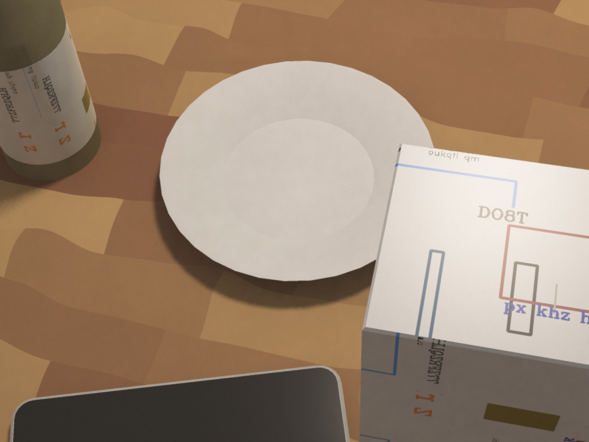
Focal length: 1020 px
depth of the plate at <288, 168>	0.565 metres.
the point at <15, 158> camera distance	0.561 metres.
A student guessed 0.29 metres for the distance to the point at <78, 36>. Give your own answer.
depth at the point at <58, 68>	0.515 metres.
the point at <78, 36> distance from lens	0.635 metres.
